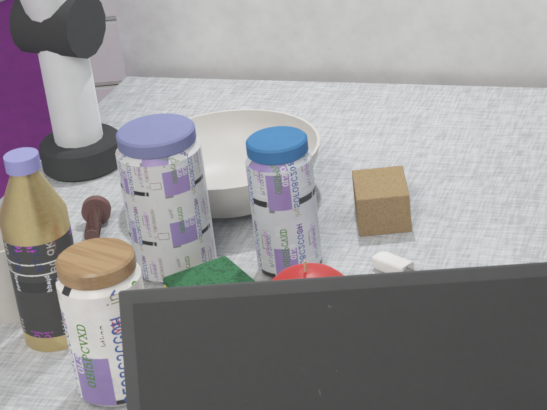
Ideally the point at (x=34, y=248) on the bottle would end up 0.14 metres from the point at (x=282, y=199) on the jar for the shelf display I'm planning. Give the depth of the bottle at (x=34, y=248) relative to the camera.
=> around 1.187 metres
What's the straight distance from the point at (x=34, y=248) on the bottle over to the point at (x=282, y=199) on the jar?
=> around 0.228 metres
